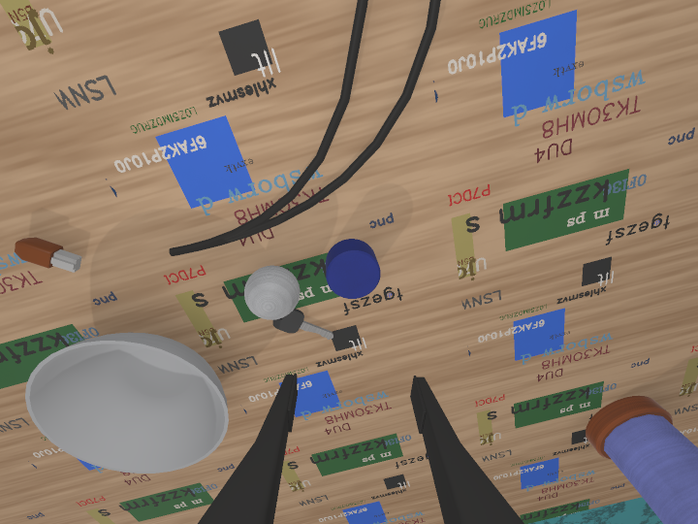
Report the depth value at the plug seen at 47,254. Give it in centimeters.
23.4 cm
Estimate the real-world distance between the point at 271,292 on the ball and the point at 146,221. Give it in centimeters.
11.2 cm
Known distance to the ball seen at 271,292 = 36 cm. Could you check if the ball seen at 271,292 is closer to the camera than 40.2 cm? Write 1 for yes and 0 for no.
1
